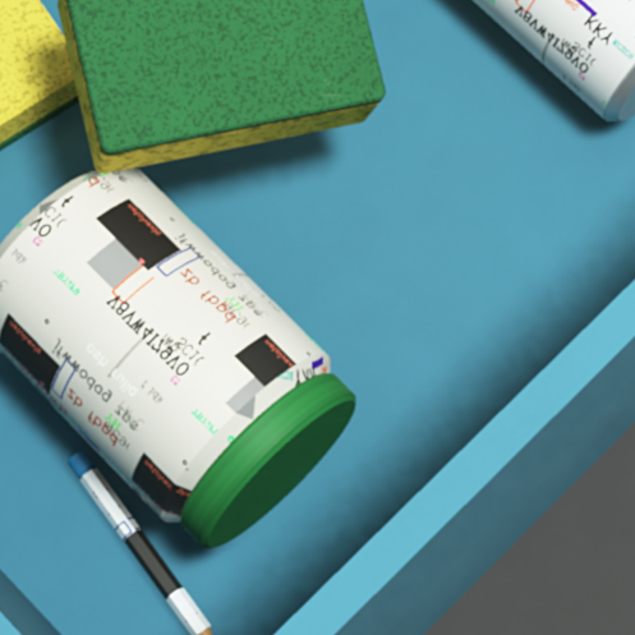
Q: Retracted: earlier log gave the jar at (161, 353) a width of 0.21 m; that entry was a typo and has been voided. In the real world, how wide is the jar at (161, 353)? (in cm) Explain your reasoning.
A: Distance from the camera ≈ 76.1 cm
Endpoints: (79, 432), (241, 270)
Size in pixels = √((241 - 79)² + (432 - 270)²) = 229 px
Focal length ≈ 1980 px
Physical size = distance from the camera × size in pixels / focal length = 76.1 × 229 / 1980 = 8.8 cm
